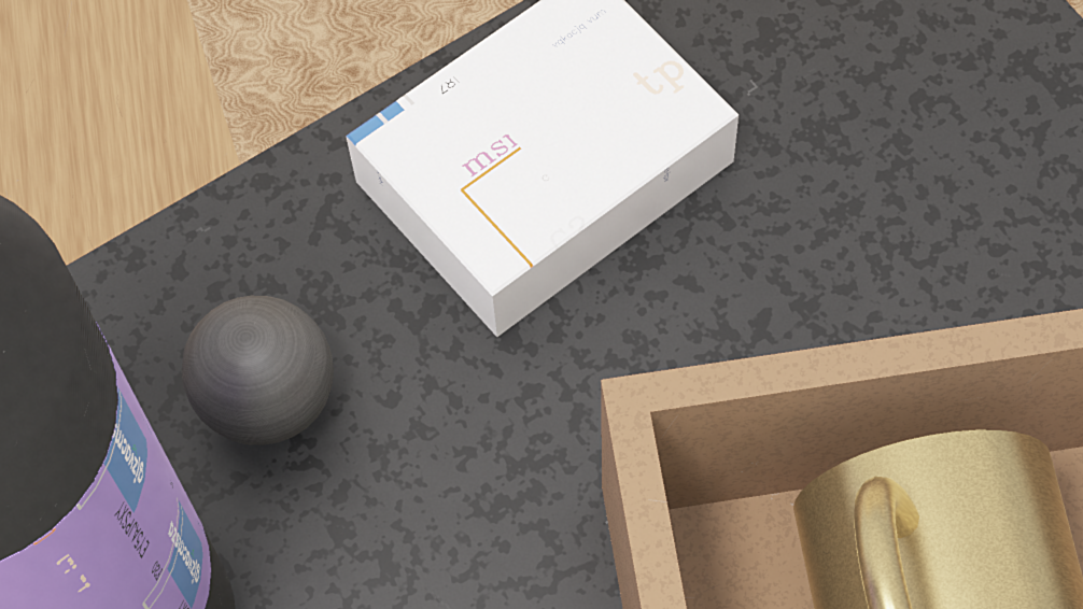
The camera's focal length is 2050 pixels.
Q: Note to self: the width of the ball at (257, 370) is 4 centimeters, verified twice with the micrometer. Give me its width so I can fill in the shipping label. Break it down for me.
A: Real size ≈ 4.0 cm, as given
So the width is 4.0 cm.
